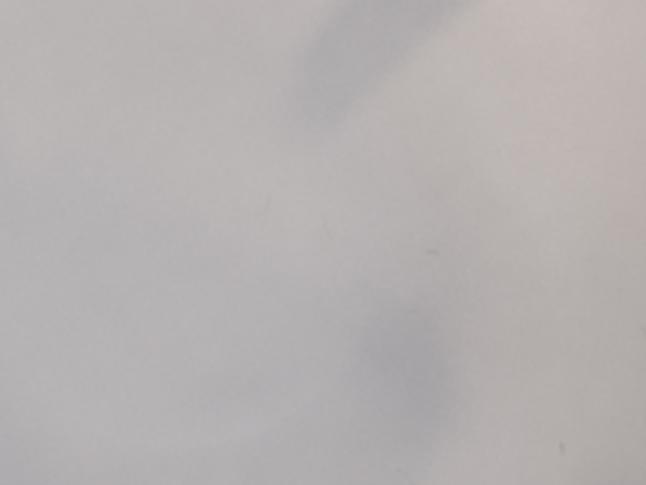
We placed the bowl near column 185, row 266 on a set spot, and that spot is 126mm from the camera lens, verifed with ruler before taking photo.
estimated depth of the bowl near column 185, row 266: 126mm
